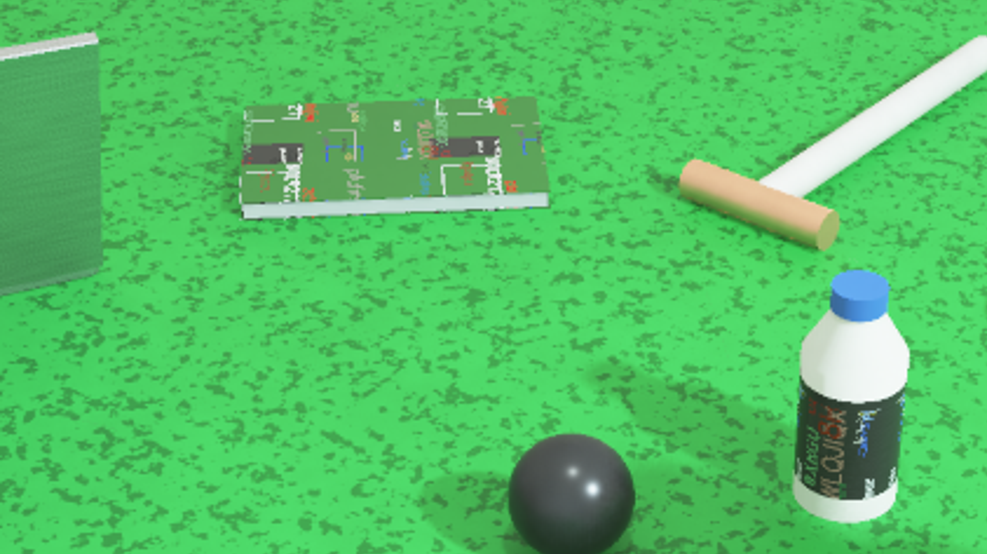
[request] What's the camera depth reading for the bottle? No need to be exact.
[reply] 117 centimetres
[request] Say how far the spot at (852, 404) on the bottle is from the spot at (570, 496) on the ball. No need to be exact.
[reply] 16 centimetres
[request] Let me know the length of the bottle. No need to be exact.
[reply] 14 centimetres
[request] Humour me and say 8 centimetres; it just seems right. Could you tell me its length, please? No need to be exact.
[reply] 14 centimetres
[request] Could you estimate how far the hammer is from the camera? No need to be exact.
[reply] 151 centimetres
